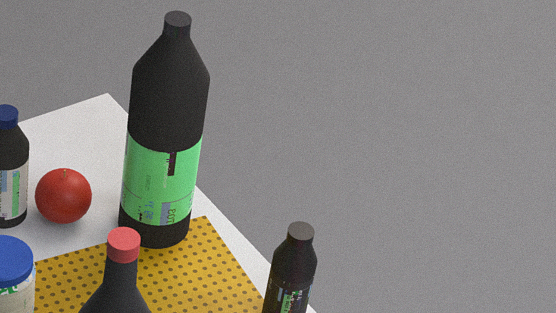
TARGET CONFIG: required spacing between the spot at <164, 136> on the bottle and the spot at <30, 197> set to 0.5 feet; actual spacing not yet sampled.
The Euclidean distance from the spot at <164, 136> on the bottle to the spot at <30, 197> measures 0.8 feet.
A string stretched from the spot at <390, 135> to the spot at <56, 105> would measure 2.5 feet.
